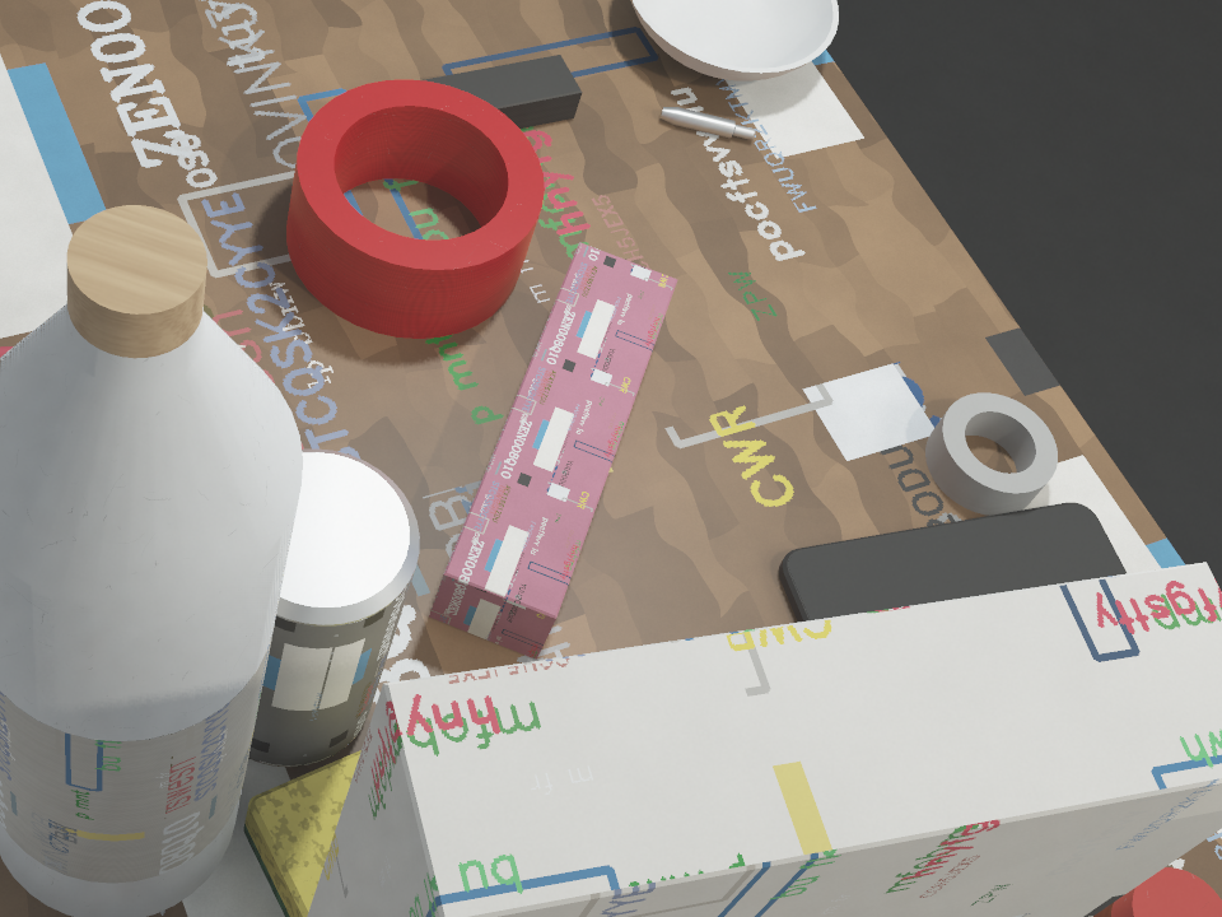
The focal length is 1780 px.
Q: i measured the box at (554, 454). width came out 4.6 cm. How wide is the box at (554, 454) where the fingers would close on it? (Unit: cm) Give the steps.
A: Actual size = 4.6 cm (your figure)
There's nothing to calculate: the width is 4.6 cm.
